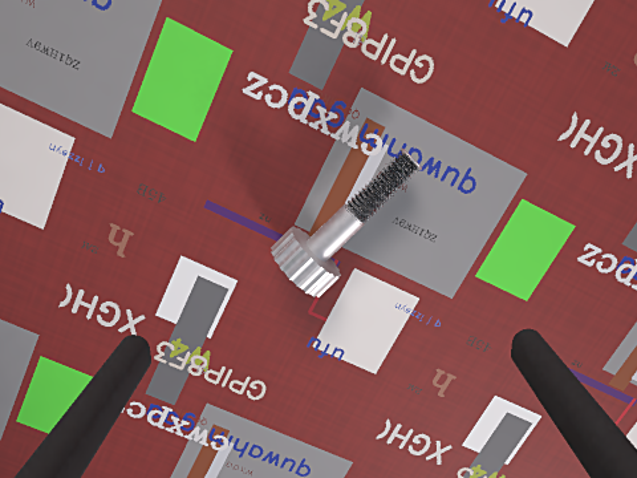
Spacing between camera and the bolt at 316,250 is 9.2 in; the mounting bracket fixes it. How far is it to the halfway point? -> That comes to 4.6 in.
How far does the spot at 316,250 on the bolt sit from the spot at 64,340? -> I get 6 in.
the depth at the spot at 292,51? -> That's 9.1 in.
